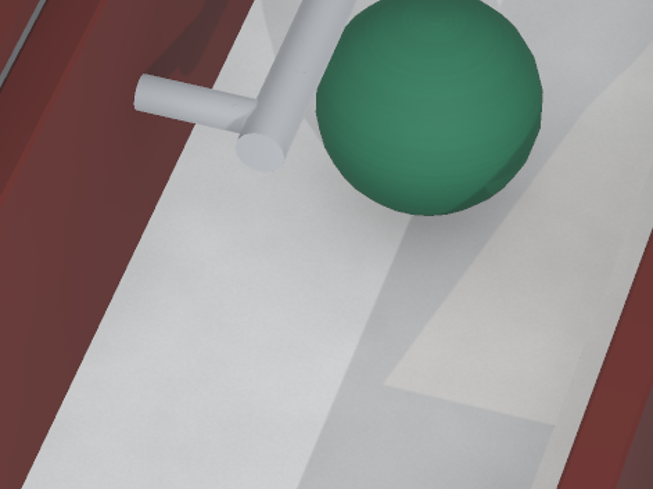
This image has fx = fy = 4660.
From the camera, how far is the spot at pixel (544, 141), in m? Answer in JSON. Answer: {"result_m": 1.201}
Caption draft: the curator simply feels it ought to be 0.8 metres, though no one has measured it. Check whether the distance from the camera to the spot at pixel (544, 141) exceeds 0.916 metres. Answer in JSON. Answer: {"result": true}
